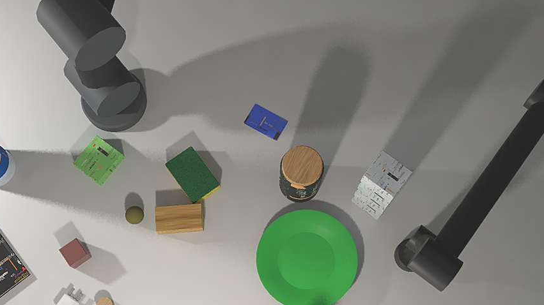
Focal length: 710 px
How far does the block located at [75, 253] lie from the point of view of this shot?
1.48 m
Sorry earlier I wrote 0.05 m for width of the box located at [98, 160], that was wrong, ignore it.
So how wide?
0.08 m
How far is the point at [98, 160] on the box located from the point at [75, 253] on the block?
0.21 m
